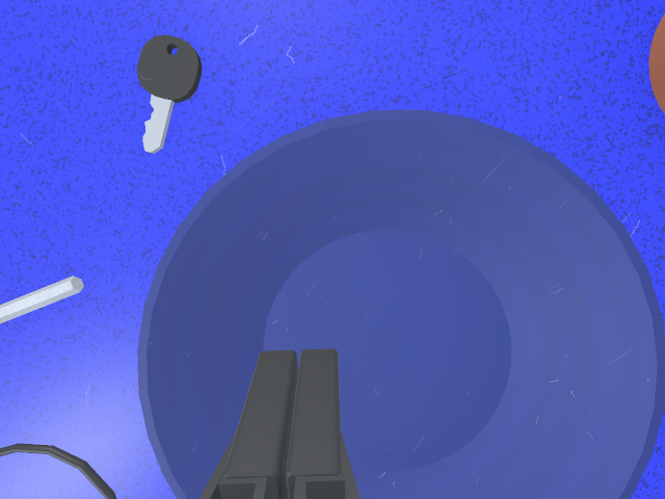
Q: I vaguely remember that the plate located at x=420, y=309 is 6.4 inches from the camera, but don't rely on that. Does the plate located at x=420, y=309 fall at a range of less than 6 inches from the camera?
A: yes
